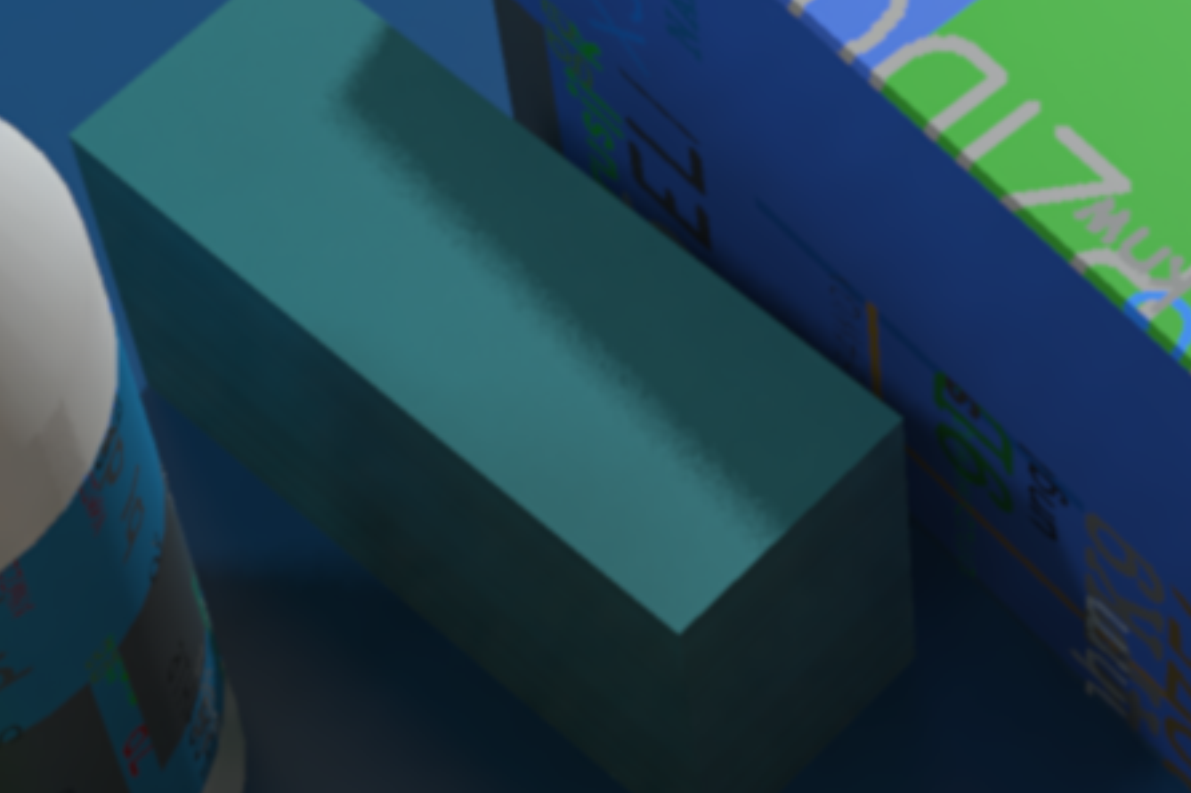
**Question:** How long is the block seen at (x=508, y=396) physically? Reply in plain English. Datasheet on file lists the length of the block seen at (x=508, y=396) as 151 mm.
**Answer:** The overall length of the block seen at (x=508, y=396) works out to 151 mm.

